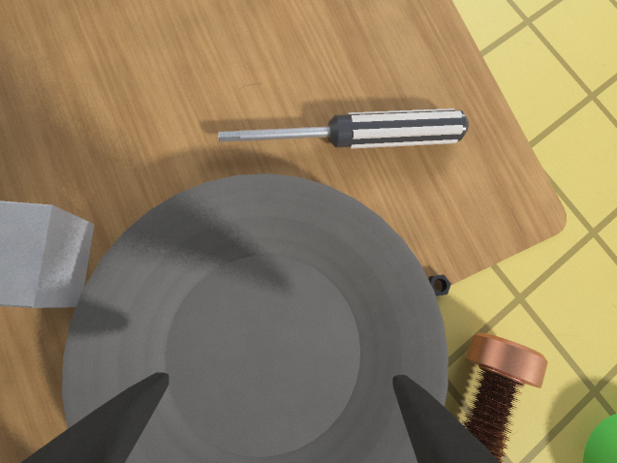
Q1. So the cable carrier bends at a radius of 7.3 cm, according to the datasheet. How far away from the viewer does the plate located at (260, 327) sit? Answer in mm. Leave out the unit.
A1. 177

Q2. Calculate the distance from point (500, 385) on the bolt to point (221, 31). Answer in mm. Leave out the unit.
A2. 215

